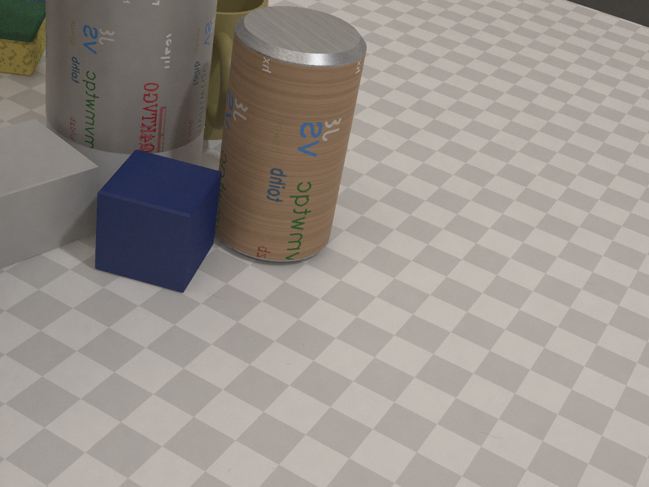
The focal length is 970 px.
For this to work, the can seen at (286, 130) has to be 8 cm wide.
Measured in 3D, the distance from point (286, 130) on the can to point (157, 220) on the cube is 8 cm.
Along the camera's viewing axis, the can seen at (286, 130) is 47 cm out.
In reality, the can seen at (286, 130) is 6 cm wide.
